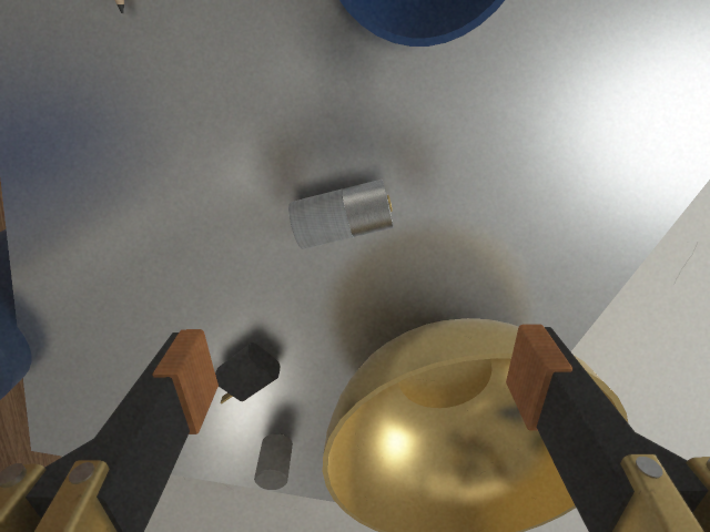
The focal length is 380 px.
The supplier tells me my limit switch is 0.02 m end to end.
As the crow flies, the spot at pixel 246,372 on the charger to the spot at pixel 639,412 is 0.306 m.
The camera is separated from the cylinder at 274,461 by 0.284 m.
